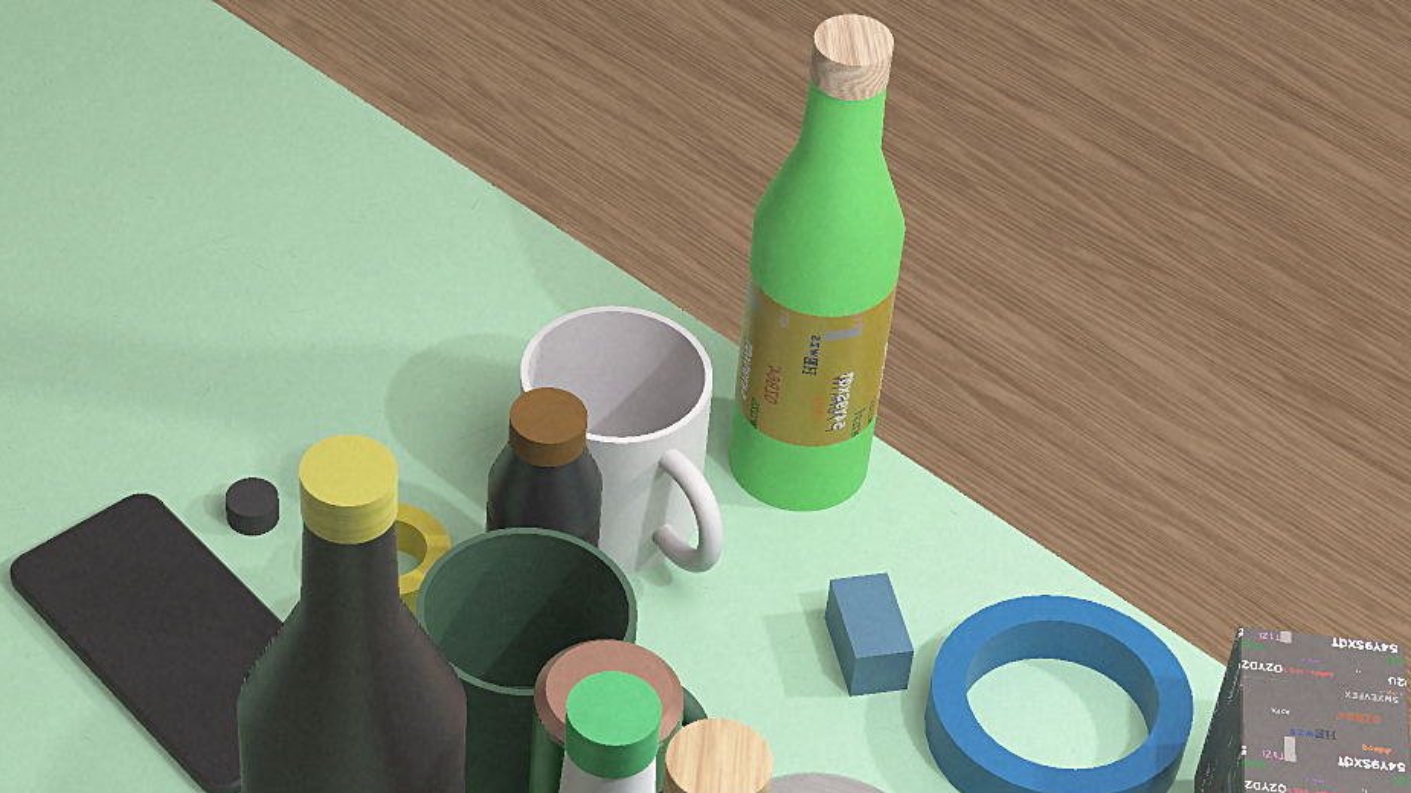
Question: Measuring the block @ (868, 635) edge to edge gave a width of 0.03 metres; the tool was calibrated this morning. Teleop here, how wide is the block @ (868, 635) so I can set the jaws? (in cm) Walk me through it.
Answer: Actual size = 3.0 cm (from the question)
So the width is 3.0 cm.
